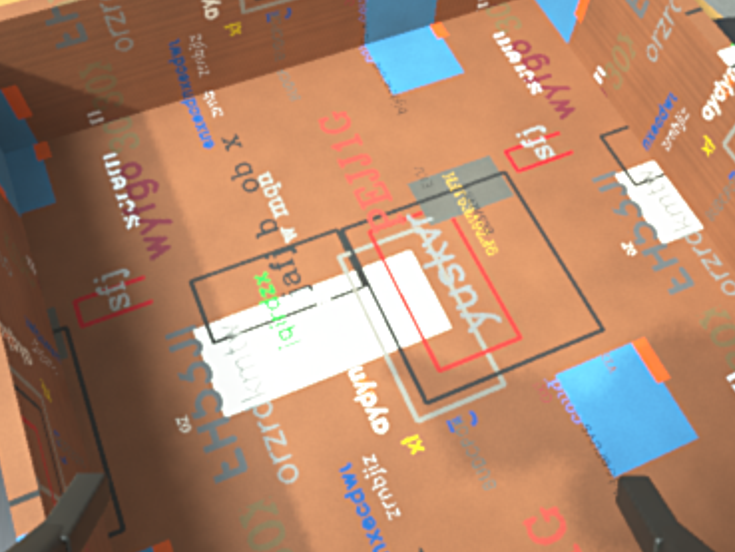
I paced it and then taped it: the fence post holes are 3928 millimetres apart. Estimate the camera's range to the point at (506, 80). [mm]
331
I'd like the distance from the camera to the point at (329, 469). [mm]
249
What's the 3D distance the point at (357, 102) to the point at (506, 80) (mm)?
66
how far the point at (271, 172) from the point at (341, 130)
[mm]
35
